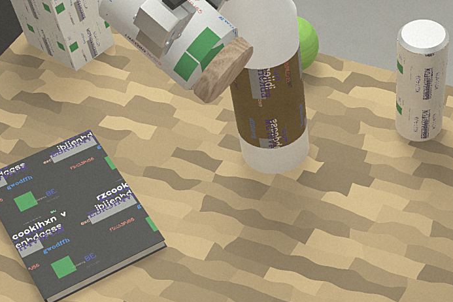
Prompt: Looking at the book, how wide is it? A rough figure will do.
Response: 13 centimetres

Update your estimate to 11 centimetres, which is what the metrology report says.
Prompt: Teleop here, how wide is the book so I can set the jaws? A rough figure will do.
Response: 11 centimetres

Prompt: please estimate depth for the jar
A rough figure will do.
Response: 54 centimetres

